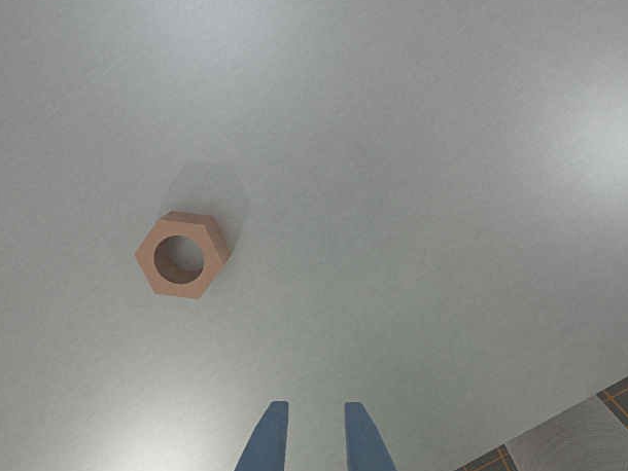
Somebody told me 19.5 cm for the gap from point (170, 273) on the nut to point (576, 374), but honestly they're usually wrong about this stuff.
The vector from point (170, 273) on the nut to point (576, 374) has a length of 22.6 cm.
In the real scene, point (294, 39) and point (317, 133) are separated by 4.5 cm, point to point.
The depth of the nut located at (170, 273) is 25.8 cm.
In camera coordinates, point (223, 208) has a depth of 26.1 cm.
